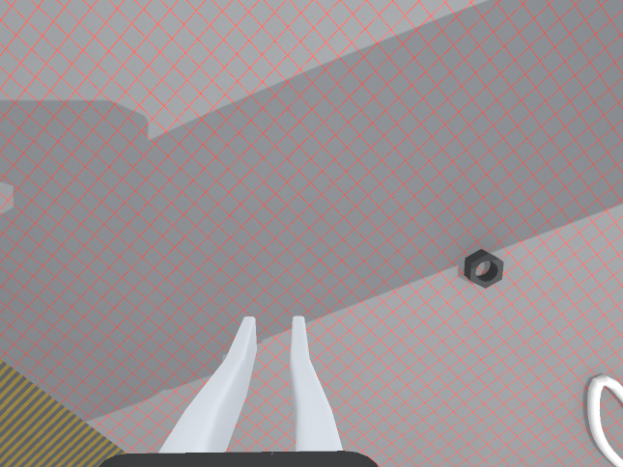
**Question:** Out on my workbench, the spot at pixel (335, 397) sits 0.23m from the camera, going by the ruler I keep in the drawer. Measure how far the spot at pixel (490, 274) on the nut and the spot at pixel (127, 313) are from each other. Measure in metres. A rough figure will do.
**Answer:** 0.19

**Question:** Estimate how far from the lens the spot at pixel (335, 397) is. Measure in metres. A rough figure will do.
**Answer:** 0.23

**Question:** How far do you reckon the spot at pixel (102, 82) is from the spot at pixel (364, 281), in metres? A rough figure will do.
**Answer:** 0.16

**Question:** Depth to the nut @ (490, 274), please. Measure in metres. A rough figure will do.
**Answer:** 0.21

